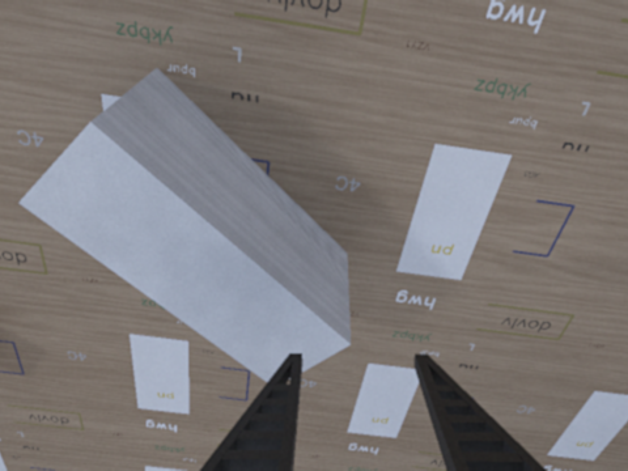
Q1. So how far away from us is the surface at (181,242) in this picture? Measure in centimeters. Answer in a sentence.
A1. The surface at (181,242) sits 17.3 centimeters from the camera.

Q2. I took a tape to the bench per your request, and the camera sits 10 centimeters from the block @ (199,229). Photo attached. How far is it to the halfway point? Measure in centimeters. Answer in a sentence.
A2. That would be 5 centimeters.

